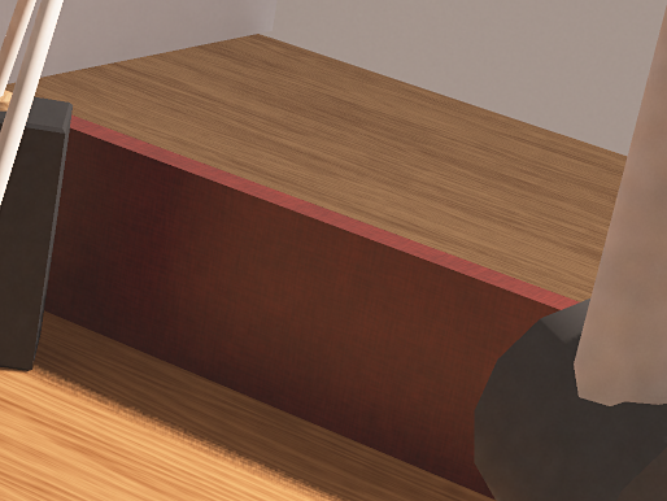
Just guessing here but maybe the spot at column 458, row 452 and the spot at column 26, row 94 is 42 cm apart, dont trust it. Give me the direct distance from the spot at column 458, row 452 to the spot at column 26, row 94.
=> 34 cm.
